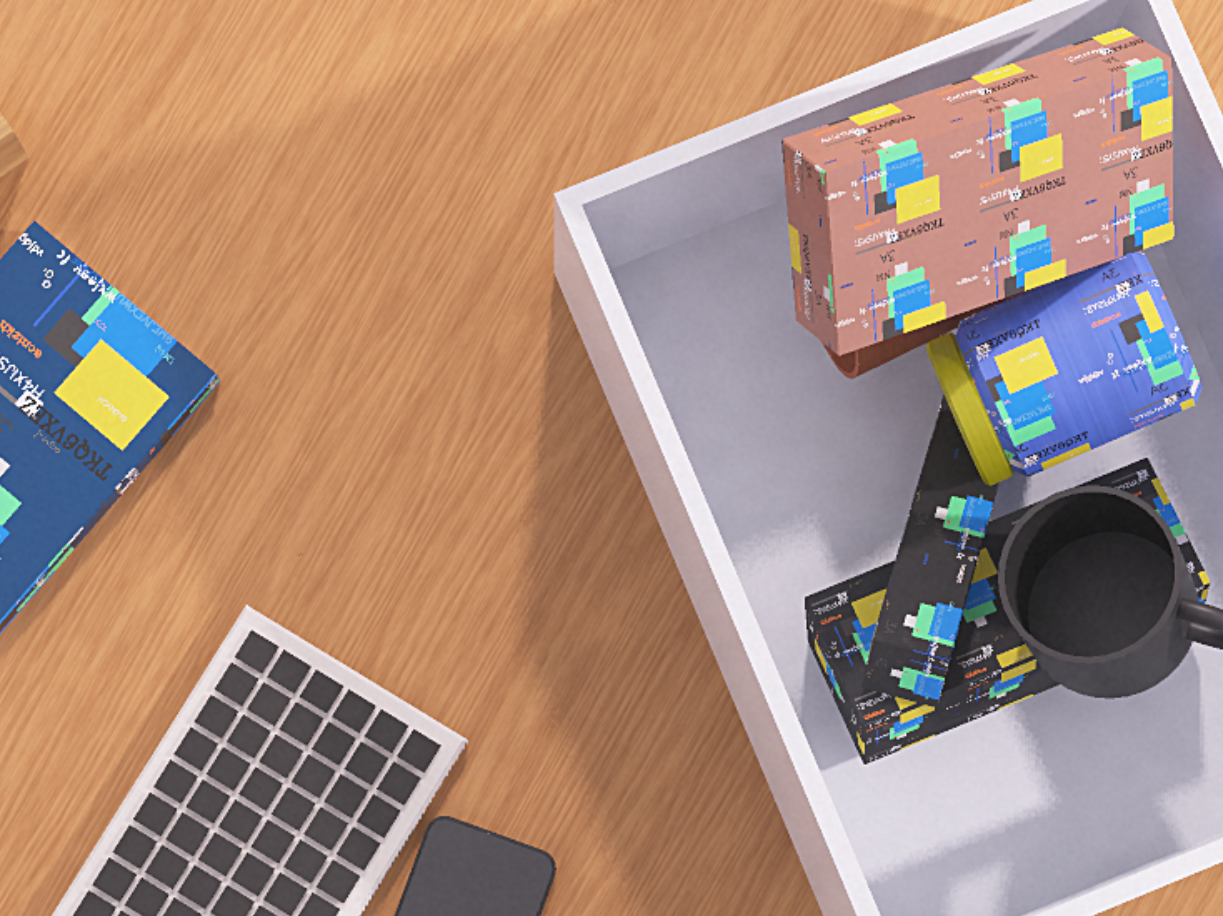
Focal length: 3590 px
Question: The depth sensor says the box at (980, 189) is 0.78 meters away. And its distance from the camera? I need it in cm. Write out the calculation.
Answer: Depth ≈ 78.0 cm (as stated)
So the depth is 78.0 cm.
